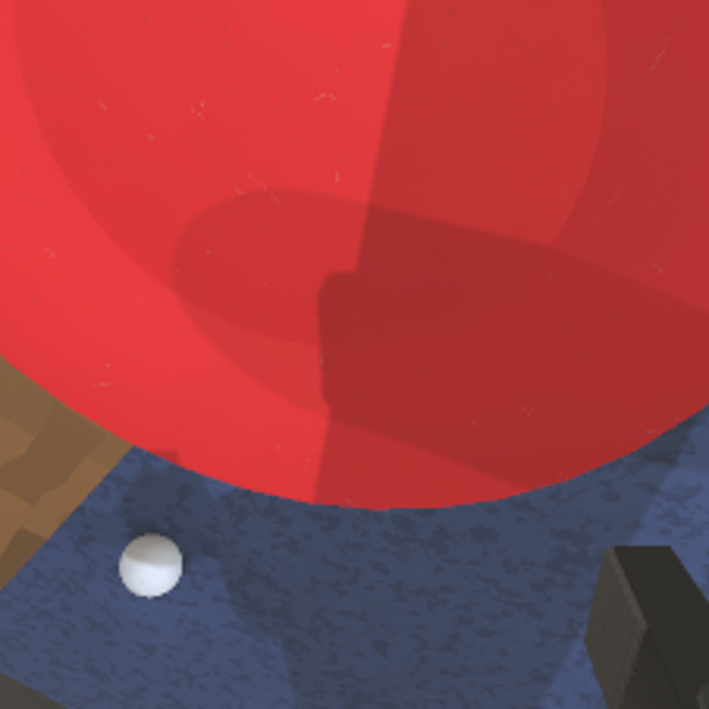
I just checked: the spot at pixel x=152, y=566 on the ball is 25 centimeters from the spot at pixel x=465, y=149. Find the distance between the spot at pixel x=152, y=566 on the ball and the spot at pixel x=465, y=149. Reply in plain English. No need to estimate: it's 25 centimeters.
